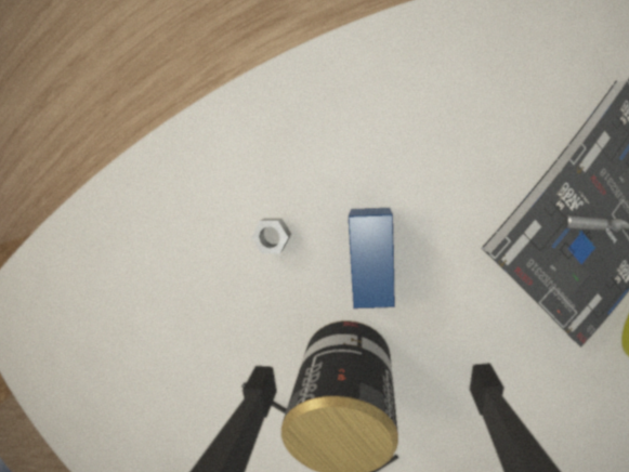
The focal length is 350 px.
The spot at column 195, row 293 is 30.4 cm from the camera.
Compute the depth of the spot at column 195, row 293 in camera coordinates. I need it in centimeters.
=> 30.4 cm
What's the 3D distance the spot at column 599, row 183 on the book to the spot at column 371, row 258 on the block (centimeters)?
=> 19.4 cm
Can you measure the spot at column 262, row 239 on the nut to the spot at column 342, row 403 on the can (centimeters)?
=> 14.2 cm
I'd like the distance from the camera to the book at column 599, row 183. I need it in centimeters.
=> 20.6 cm
